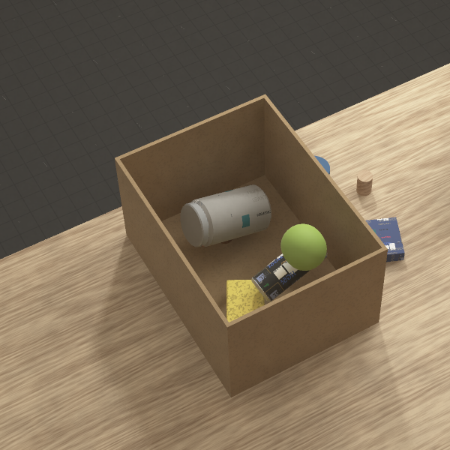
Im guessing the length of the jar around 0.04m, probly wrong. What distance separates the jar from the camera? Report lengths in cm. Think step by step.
Actual size ≈ 16.5 cm
Edges: (181, 228), (269, 203)
Size in the image = √((269 - 181)² + (228 - 203)²) = 91 px
Focal length ≈ 1260 px
Distance from the camera = focal length × actual size / size in the image = 1260 × 16.5 / 91 = 228.5 cm
